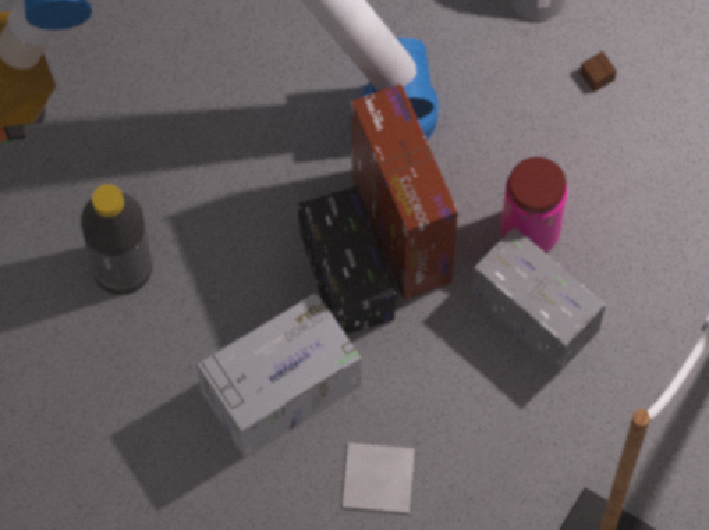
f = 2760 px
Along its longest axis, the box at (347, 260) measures 0.14 m.
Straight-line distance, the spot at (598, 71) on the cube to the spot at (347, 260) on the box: 0.36 m.
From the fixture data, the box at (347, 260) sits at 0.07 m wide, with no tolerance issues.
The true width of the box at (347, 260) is 0.07 m.
